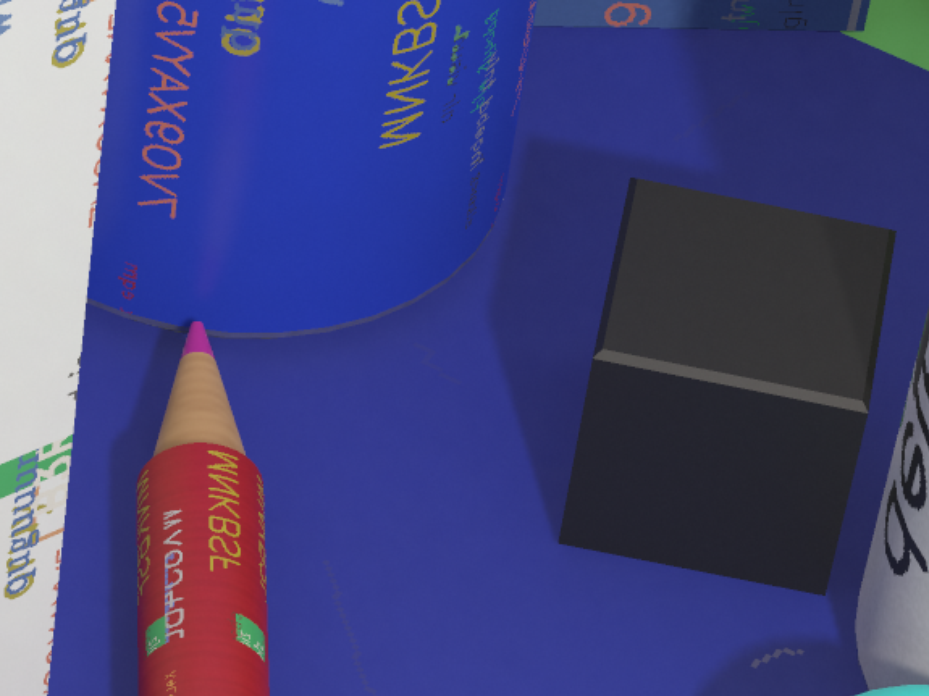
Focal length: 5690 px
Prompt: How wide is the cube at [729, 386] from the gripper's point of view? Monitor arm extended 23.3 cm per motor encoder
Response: about 3.4 cm

